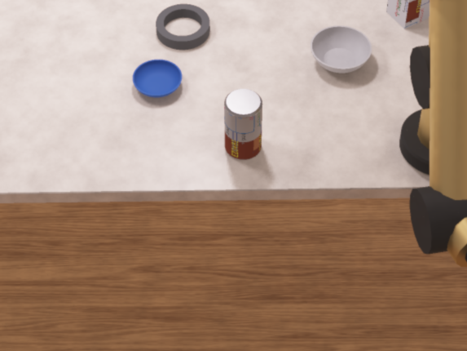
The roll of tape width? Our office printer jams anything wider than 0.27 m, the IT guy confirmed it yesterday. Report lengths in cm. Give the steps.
Distance ≈ 216.3 cm
Edge pixels: (156, 26), (209, 26)
Size in pixels = 209 − 156 = 53 px
Focal length ≈ 1100 px
True size = distance × size in pixels ÷ focal length = 216.3 × 53 ÷ 1100 = 10.4 cm
